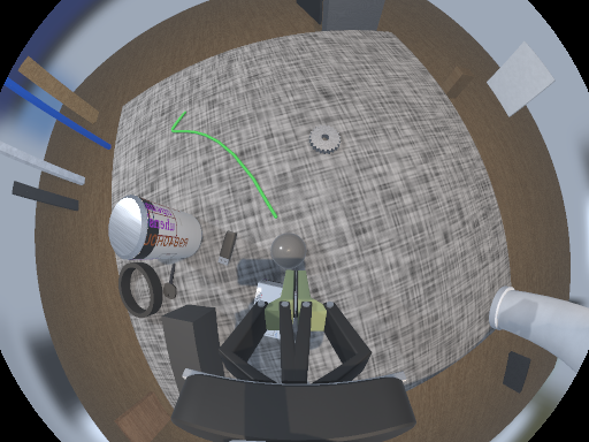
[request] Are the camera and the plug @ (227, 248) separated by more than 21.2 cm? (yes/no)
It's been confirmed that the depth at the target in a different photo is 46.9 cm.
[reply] Yes.
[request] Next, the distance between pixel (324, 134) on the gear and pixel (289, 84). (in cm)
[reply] Around 13 cm.
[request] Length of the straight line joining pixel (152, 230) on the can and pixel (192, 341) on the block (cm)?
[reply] Around 13.3 cm.
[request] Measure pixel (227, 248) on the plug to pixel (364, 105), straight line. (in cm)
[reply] Around 31.2 cm.
